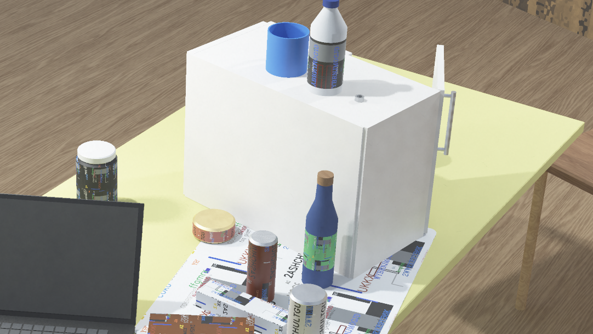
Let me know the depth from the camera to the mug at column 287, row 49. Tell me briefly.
9 ft from the camera.
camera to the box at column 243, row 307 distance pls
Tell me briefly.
8.5 ft.
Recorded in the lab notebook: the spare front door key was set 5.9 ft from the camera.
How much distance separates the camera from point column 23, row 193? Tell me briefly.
13.9 ft, roughly.
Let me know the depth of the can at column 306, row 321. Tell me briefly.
It's 8.1 ft away.
